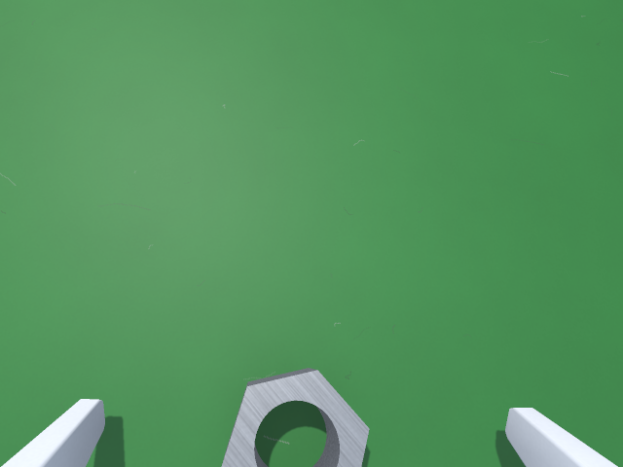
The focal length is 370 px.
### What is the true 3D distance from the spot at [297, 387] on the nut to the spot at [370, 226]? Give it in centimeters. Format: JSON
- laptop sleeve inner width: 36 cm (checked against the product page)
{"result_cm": 6}

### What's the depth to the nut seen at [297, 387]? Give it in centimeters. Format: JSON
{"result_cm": 9.4}

